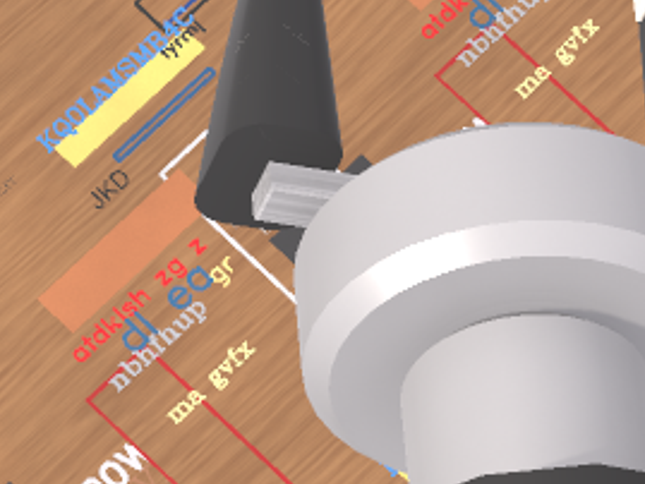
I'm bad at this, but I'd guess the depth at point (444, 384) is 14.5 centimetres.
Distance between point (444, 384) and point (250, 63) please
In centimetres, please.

Somewhere around 6.7 centimetres.

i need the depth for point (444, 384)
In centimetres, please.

101.1 centimetres.

